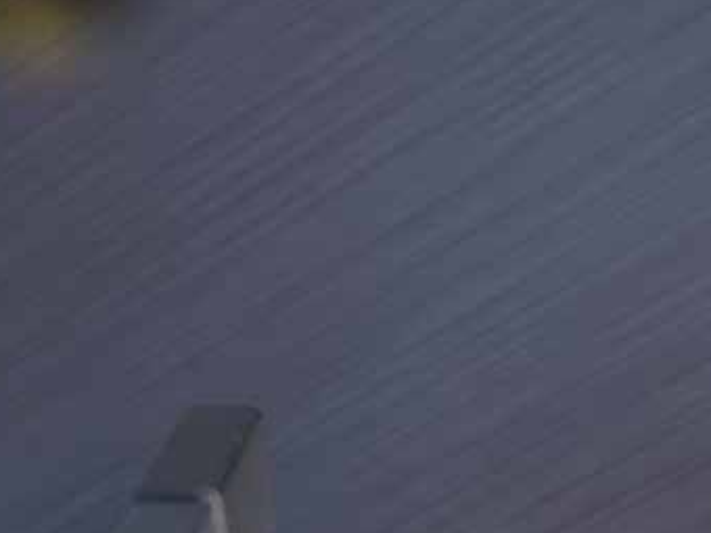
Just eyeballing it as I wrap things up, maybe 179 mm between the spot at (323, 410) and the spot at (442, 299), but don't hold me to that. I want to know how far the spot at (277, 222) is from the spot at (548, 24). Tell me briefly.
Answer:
Estimated: 72 mm.
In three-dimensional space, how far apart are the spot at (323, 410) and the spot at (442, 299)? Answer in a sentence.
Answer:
It comes to 34 mm.
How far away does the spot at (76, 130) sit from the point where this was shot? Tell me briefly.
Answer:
258 mm or so.
